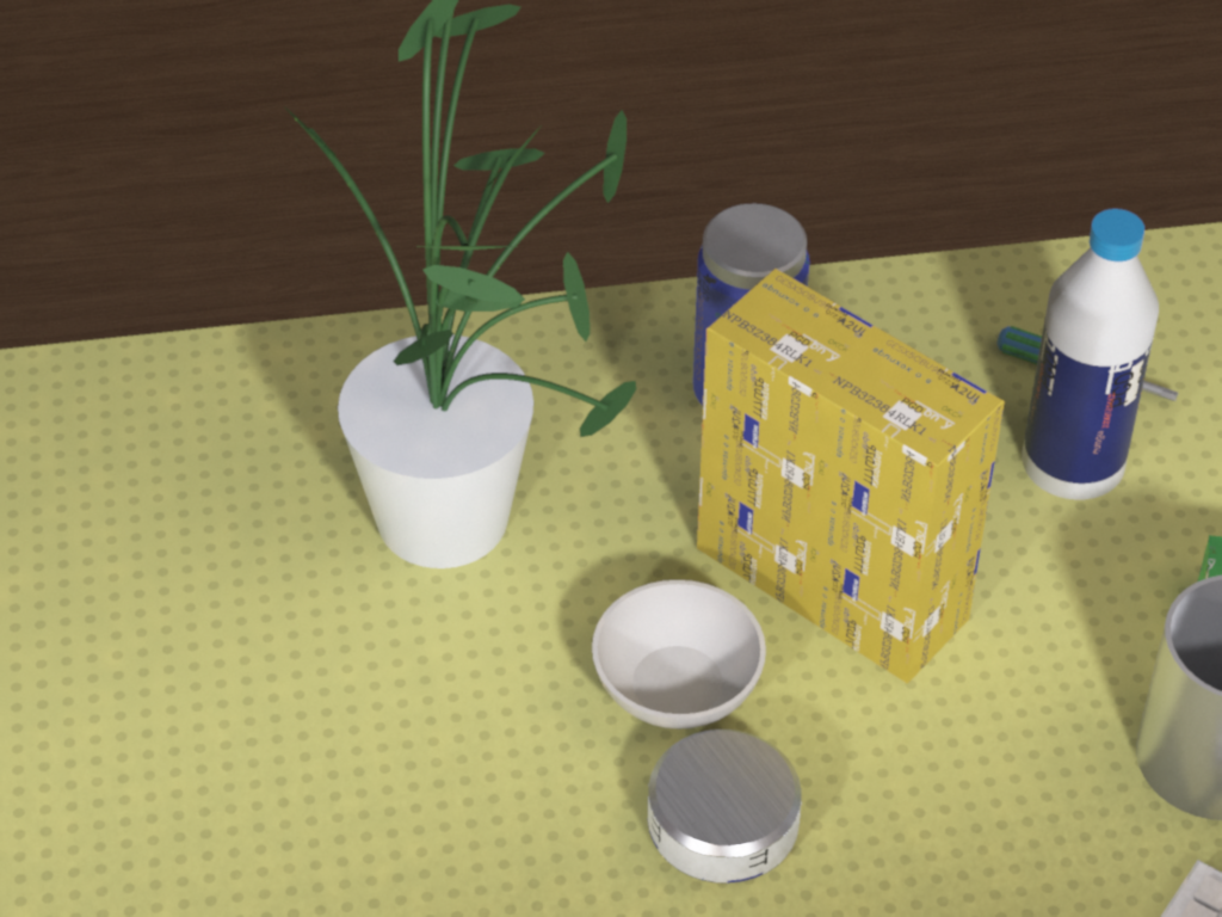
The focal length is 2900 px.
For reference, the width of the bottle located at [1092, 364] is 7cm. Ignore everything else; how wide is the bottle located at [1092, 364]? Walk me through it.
Actual size ≈ 7.0 cm (given)
So the width is 7.0 cm.
